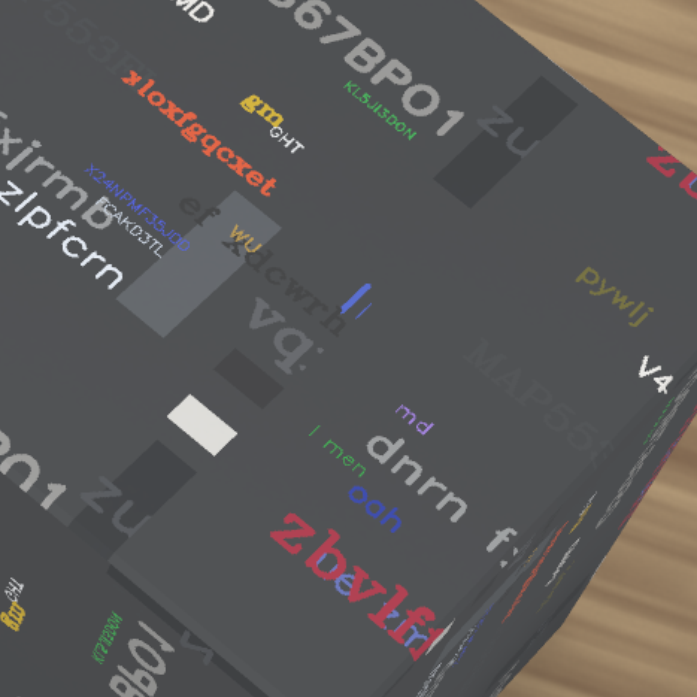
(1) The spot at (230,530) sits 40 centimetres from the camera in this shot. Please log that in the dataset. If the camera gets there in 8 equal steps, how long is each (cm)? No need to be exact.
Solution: 5 centimetres.
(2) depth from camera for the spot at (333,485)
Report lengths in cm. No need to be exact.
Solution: Approximately 41 centimetres.
